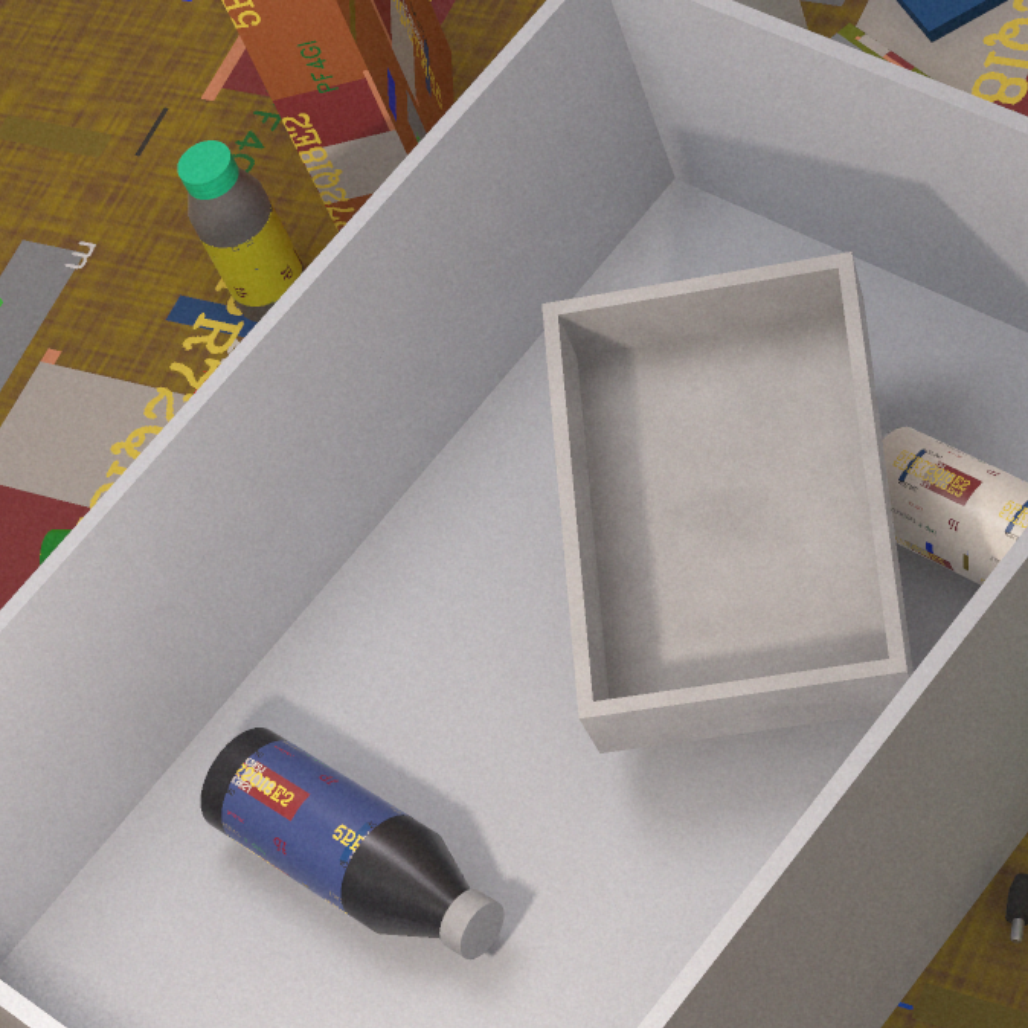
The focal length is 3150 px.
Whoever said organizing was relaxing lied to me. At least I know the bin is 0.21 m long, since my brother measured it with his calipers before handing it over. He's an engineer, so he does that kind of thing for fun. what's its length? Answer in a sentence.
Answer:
The true length of the bin, not its pixel size, is 0.21 m.
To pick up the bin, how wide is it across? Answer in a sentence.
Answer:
Measured across, the bin comes to 0.15 m.
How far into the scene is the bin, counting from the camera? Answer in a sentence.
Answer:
The bin is at a depth of 1.45 m.
